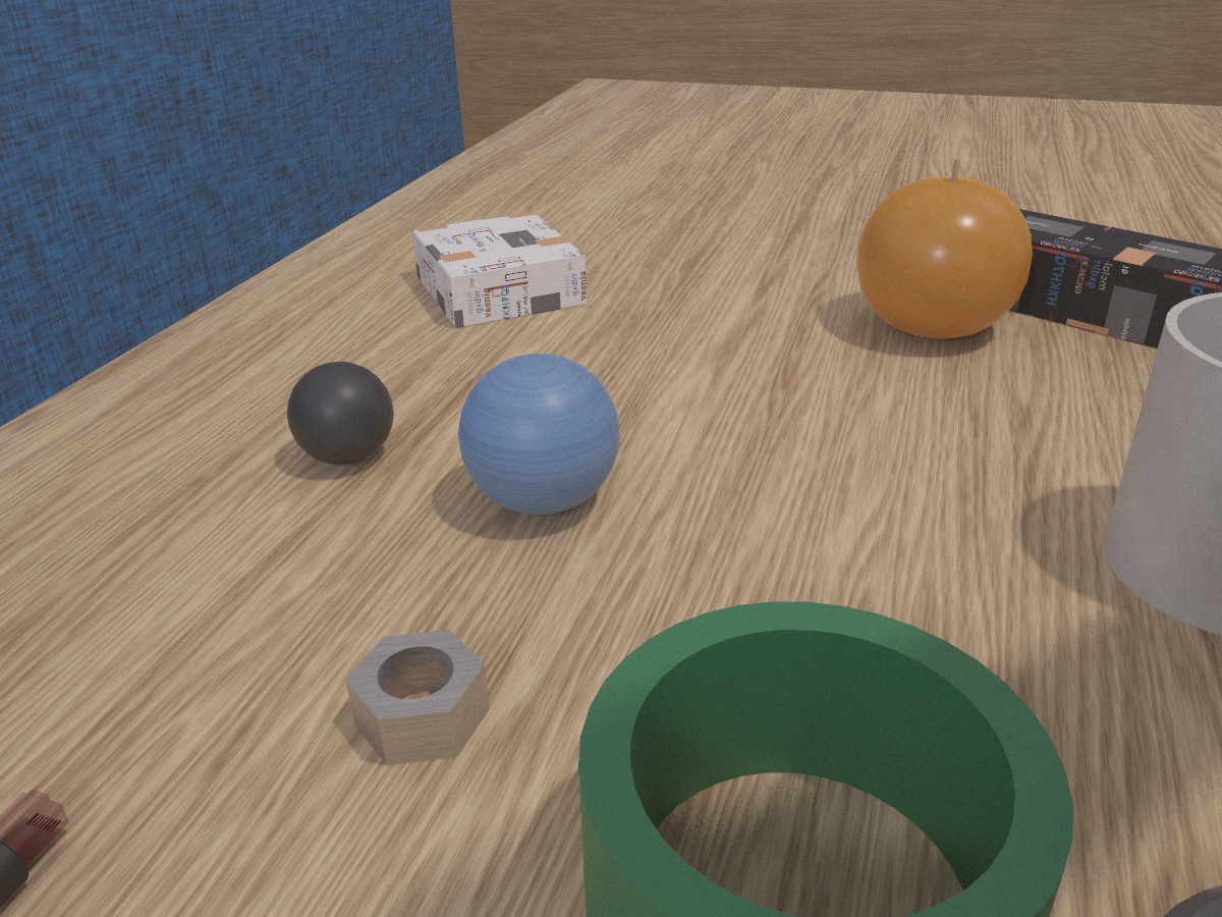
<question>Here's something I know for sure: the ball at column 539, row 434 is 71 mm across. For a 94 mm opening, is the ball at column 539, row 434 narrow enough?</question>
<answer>Yes.</answer>
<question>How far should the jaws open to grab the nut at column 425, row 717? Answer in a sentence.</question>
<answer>The span of the nut at column 425, row 717 from edge to edge is 47 mm.</answer>
